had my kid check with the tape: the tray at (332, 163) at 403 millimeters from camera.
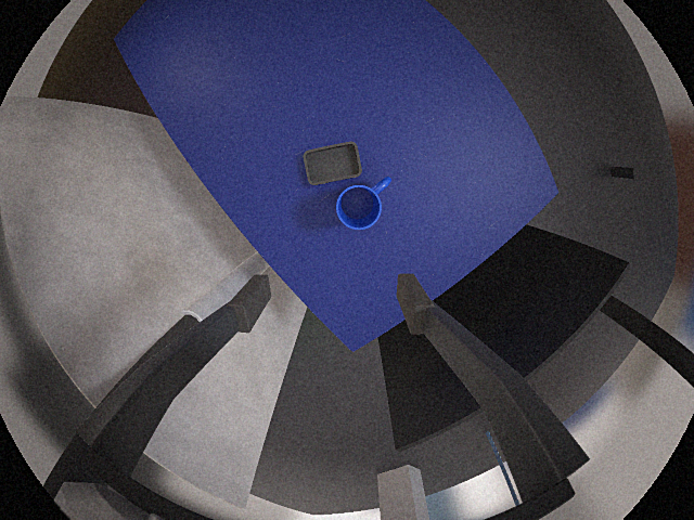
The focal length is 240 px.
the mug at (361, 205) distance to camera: 425 millimeters
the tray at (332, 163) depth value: 403 millimeters
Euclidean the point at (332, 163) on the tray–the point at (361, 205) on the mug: 95 millimeters
